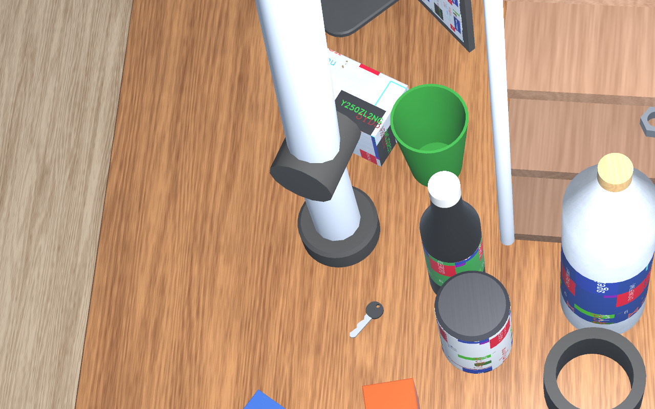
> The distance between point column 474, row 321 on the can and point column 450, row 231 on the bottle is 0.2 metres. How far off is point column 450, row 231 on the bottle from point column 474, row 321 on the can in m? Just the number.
0.2
